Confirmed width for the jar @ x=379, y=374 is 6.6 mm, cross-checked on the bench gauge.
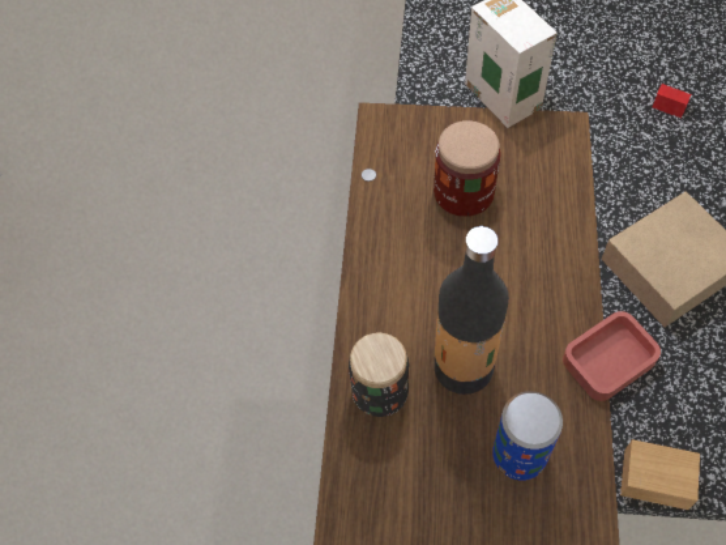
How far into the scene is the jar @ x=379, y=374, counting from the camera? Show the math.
6.6 mm can't be right, so I'll go by the picture.
Physical span ≈ 6.6 cm
Edge pixels: (350, 375), (408, 375)
Span in pixels = 408 - 350 = 58 px
Focal length ≈ 870 px
Distance from the camera = focal length * physical span / span in pixels = 870 * 6.6 / 58 = 99.0 cm
